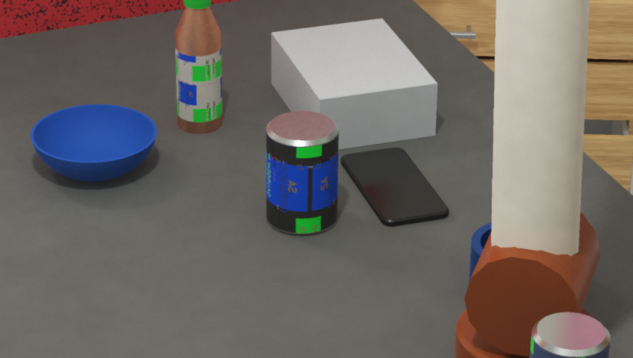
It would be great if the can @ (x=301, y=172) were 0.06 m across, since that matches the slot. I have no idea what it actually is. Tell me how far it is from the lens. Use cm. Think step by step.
Real size ~ 7.3 cm
Edge pixels: (266, 173), (337, 173)
Size in the image = 337 - 266 = 71 px
Focal length ~ 2030 px
Distance from the camera = focal length * real size / size in the image = 2030 * 7.3 / 71 = 208.7 cm
